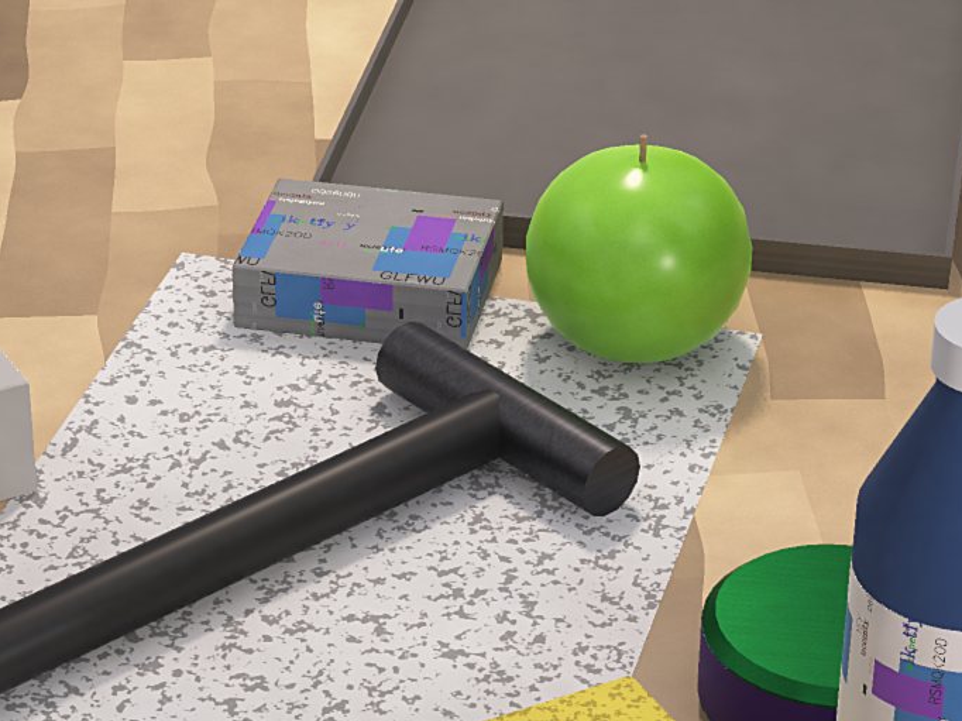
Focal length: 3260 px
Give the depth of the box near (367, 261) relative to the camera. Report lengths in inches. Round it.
48 inches
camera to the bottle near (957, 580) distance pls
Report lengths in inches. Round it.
34 inches
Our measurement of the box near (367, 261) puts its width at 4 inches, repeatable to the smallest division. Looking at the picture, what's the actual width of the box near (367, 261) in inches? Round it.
4 inches
